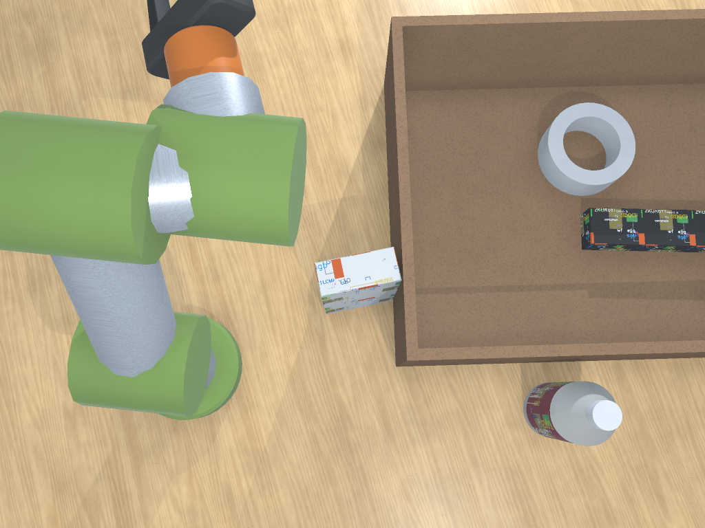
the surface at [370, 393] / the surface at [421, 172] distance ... 31 centimeters
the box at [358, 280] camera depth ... 70 centimeters
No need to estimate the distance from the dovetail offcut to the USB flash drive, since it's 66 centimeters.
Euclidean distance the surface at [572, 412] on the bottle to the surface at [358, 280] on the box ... 27 centimeters
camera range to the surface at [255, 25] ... 94 centimeters
